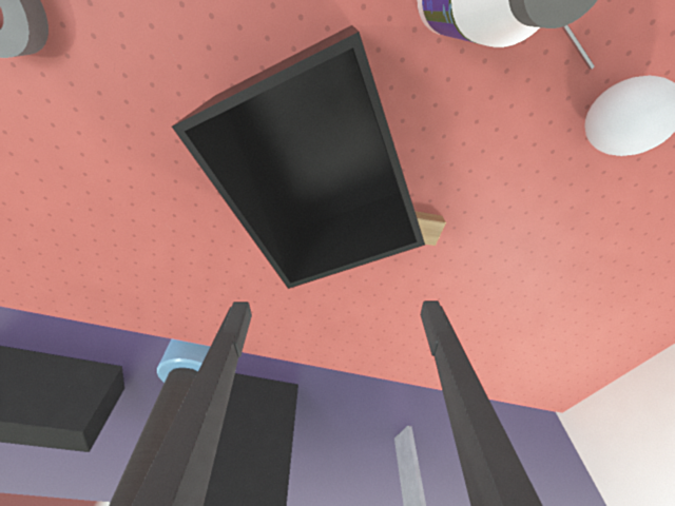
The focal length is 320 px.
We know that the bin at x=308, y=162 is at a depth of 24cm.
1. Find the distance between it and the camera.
24cm
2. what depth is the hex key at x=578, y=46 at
around 19.5cm
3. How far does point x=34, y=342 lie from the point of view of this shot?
around 134.8cm
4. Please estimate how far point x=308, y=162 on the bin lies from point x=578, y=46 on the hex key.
around 18.7cm
